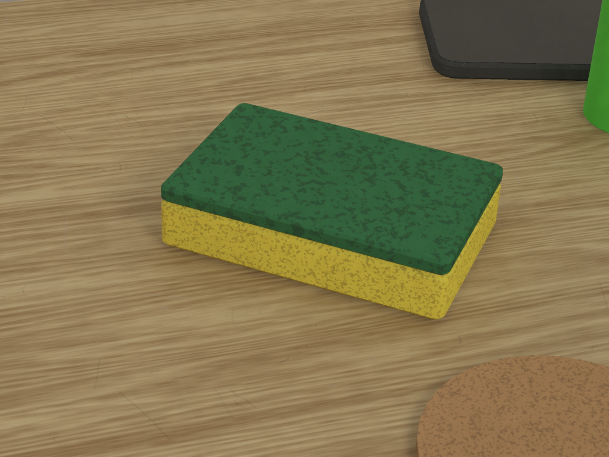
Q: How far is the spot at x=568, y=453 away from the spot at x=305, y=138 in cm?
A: 16.6 centimeters
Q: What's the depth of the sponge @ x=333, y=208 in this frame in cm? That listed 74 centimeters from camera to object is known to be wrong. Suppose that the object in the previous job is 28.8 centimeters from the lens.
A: 48.2 centimeters
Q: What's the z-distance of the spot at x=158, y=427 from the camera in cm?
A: 42.4 centimeters
